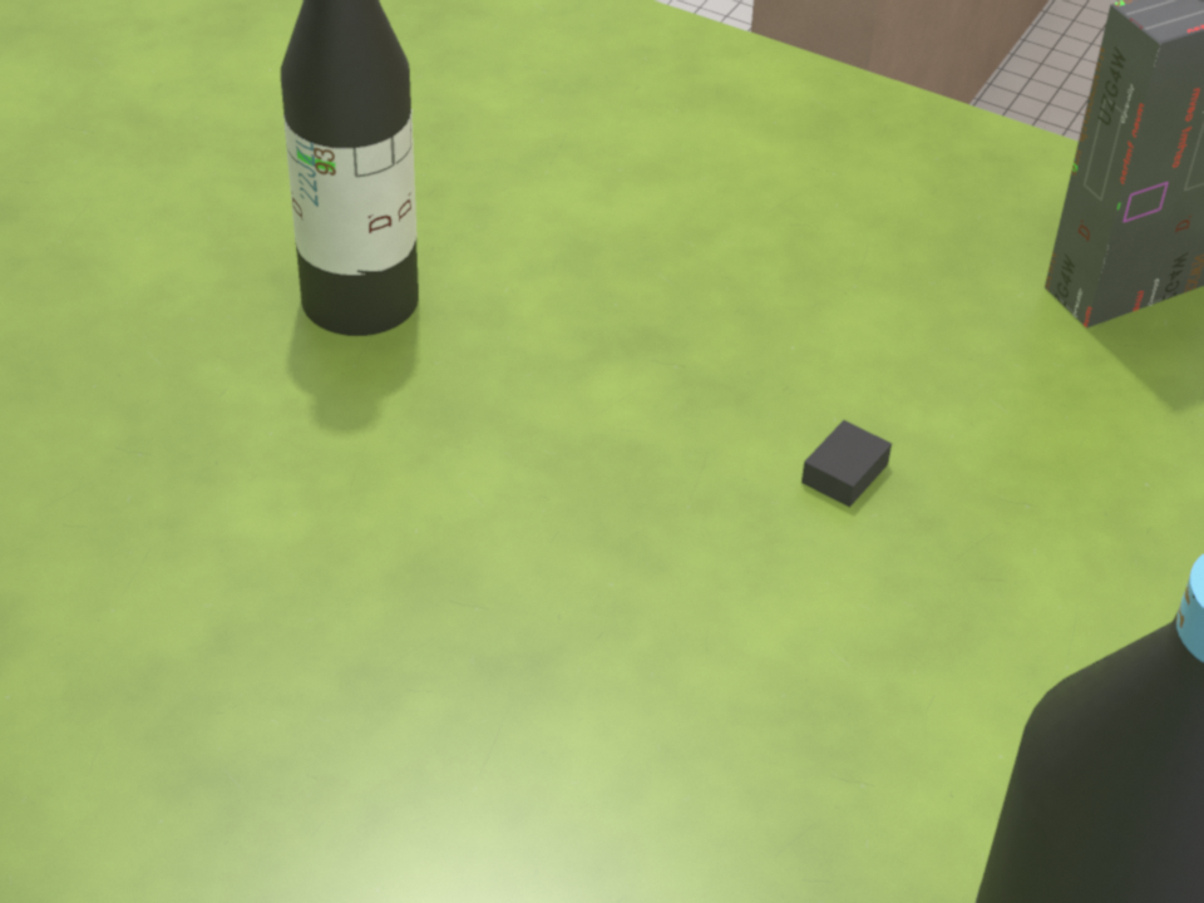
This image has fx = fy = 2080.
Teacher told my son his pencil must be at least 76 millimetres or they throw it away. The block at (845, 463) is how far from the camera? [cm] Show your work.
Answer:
Real size ≈ 3.1 cm
Endpoints: (816, 448), (876, 478)
Size in pixels = √((876 − 816)² + (478 − 448)²) = 67 px
Distance = focal length × real size / size in pixels = 2080 × 3.1 / 67 = 96.2 cm
